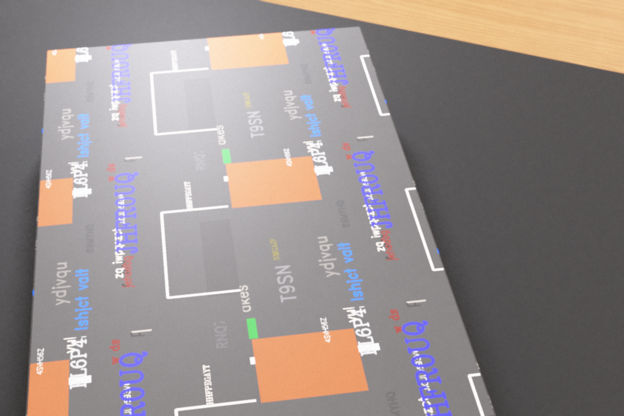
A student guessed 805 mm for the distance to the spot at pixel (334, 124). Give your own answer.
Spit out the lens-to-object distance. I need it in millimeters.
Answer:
581
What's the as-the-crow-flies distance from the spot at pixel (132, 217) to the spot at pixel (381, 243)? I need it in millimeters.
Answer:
121
